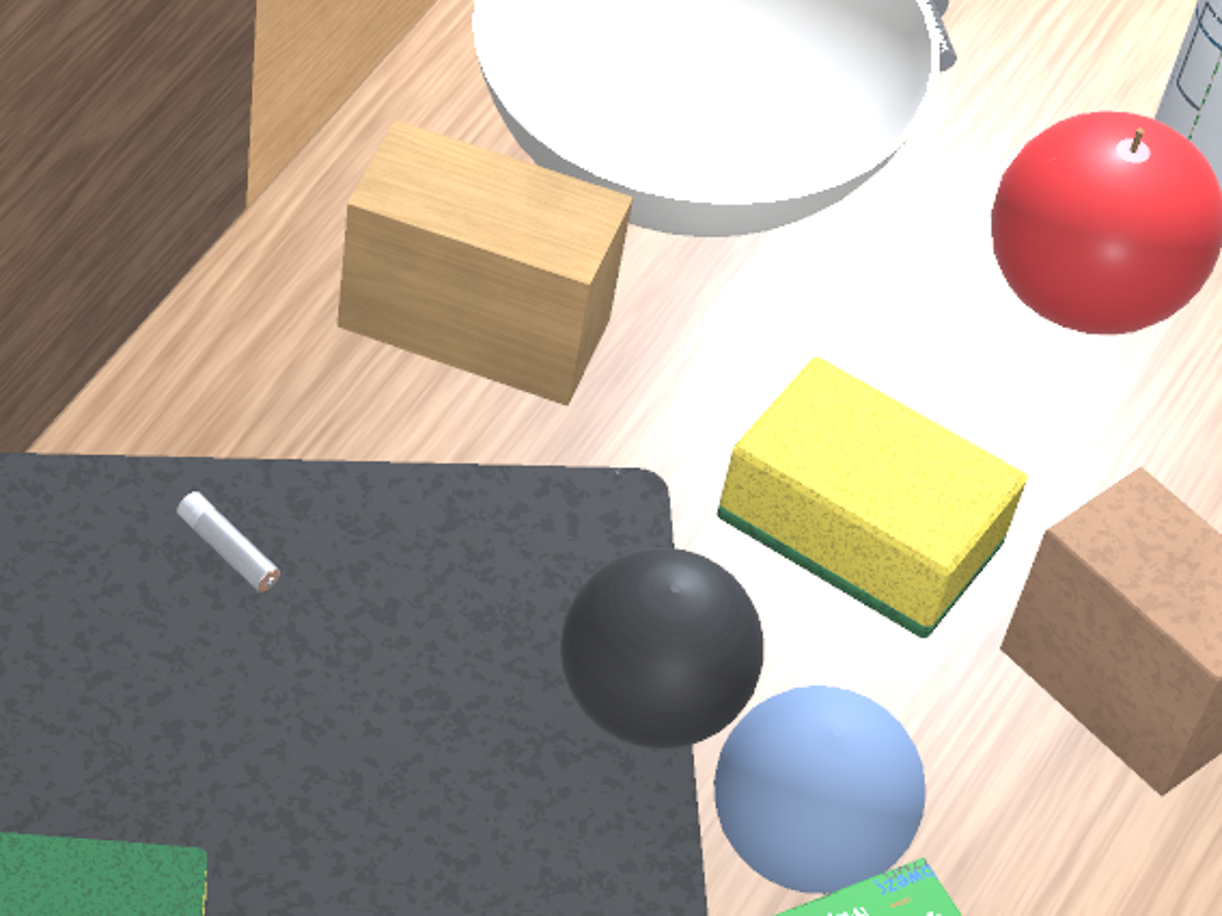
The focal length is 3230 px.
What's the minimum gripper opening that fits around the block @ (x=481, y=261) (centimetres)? Roughly 10 cm
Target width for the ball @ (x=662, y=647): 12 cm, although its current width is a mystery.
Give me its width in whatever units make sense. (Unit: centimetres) Roughly 6.5 cm
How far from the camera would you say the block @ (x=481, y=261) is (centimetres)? Roughly 113.6 cm
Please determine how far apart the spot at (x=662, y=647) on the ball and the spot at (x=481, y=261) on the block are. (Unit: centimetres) Roughly 17.3 cm
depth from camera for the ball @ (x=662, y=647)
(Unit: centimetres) Roughly 103.6 cm
